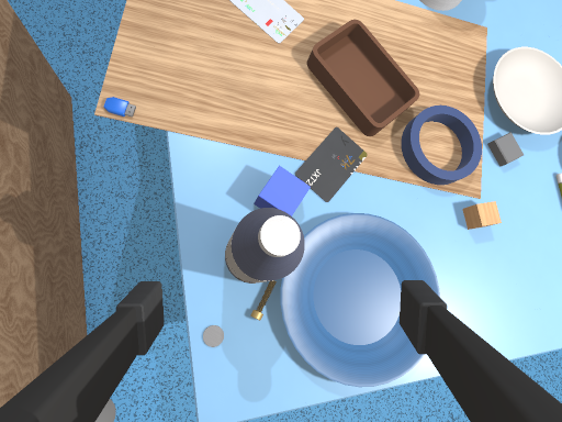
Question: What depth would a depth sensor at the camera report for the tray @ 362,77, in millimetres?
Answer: 521 mm

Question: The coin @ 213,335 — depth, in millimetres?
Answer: 424 mm

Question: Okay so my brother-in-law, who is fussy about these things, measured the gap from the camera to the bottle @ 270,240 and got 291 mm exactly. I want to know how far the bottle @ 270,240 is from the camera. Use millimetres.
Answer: 291 mm

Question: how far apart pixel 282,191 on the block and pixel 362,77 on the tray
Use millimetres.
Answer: 208 mm

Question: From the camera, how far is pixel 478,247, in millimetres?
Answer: 509 mm

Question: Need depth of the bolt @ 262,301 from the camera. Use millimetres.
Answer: 435 mm

